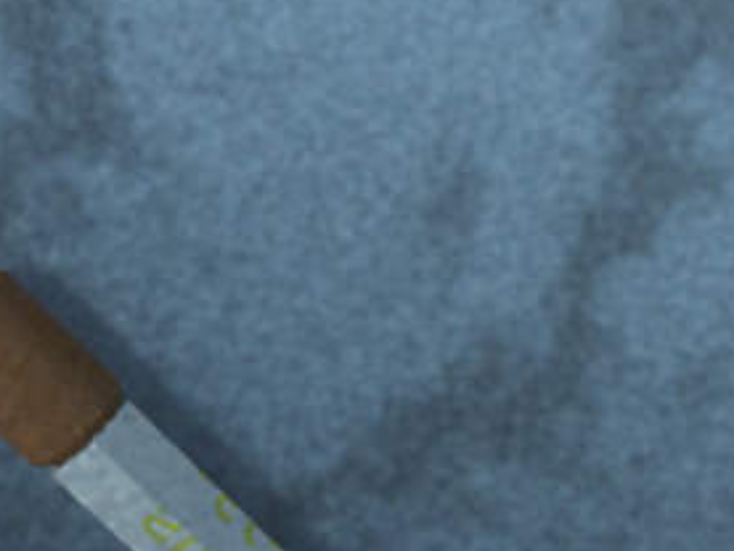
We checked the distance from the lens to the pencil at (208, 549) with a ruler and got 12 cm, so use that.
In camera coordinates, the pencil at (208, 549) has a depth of 12 cm.
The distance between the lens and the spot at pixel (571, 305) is 12 cm.
